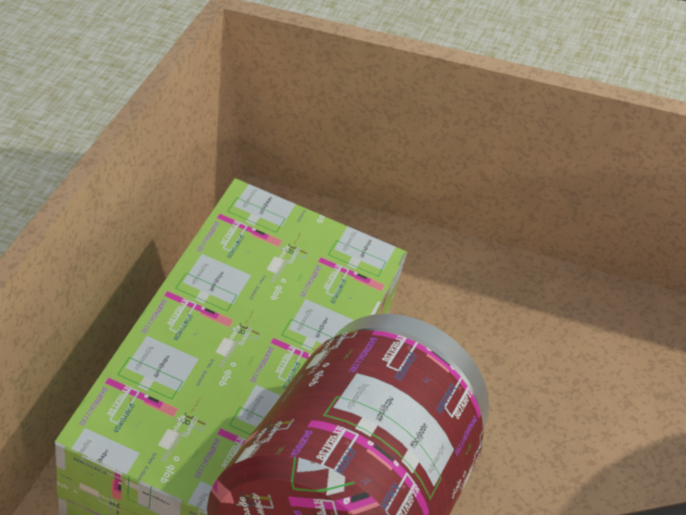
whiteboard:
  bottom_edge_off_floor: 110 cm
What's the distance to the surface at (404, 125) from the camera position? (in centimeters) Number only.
67
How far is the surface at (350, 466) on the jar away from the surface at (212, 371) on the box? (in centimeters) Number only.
13.3
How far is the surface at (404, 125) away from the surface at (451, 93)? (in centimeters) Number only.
3.8
